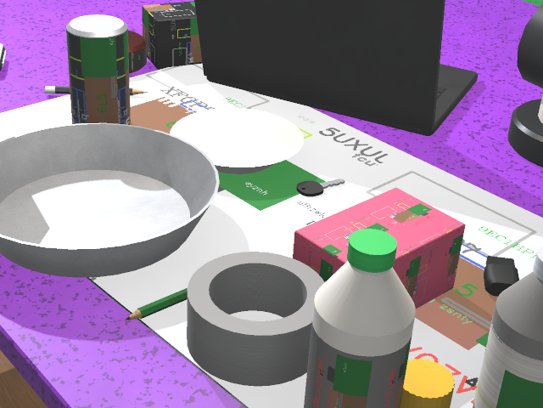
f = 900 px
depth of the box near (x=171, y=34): 117.9 cm.
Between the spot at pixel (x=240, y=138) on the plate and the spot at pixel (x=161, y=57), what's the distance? 23.5 cm.
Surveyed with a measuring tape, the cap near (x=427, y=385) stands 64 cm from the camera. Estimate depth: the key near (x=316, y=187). 92.9 cm.
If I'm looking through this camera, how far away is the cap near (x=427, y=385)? 64 cm.
